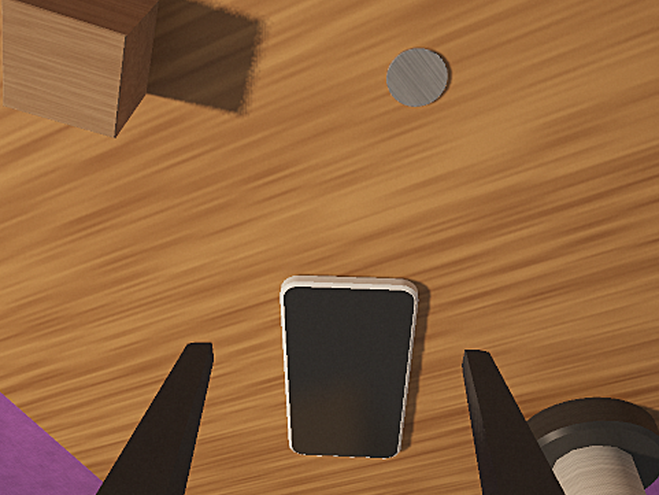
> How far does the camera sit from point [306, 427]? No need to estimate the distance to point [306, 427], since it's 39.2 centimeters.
39.2 centimeters
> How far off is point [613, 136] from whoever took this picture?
about 26.9 centimeters
